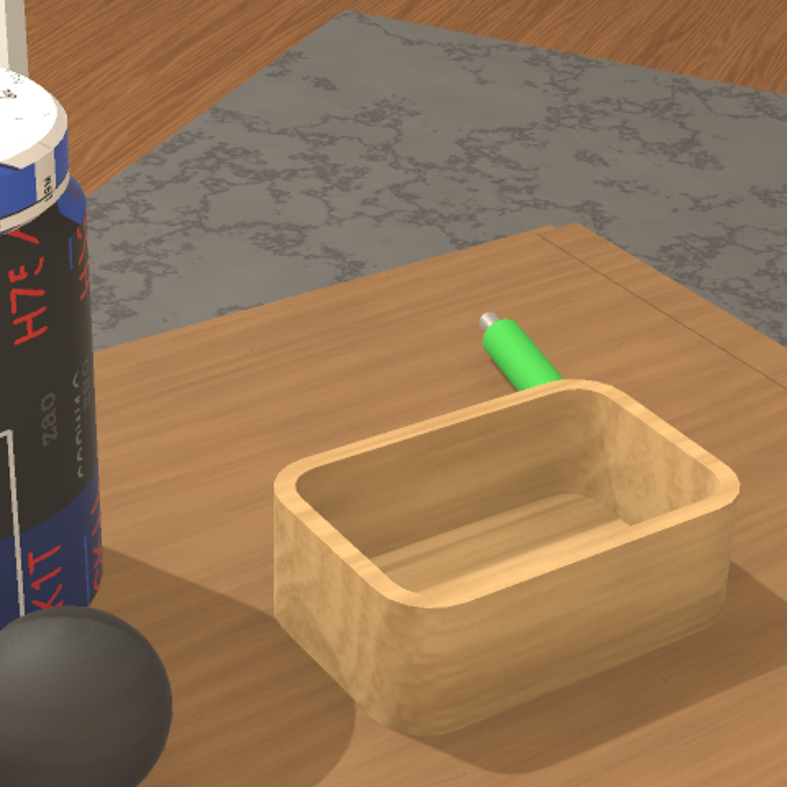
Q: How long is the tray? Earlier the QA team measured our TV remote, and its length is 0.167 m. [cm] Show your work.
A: Distance ≈ 46.4 cm
Endpoints: (280, 624), (738, 483)
Apparent size = √((738 − 280)² + (624 − 483)²) = 479 px
Focal length ≈ 2100 px
Real size = distance × apparent size / focal length = 46.4 × 479 / 2100 = 10.6 cm
